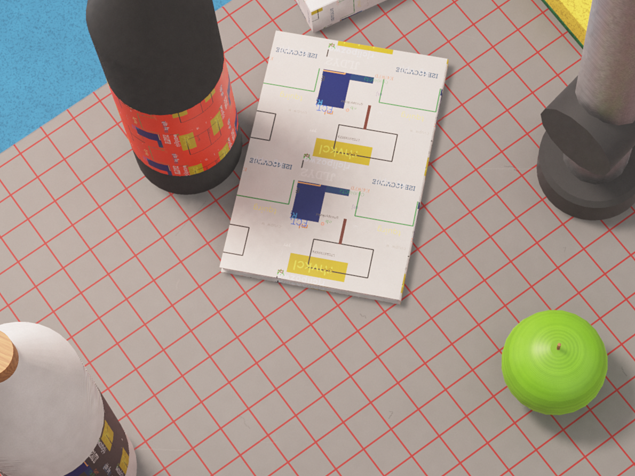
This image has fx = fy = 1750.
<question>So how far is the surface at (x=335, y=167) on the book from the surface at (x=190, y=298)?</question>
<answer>My estimate is 0.16 m.</answer>
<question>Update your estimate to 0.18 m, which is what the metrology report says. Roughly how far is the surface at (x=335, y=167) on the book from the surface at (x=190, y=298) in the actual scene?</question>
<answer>I get 0.18 m.</answer>
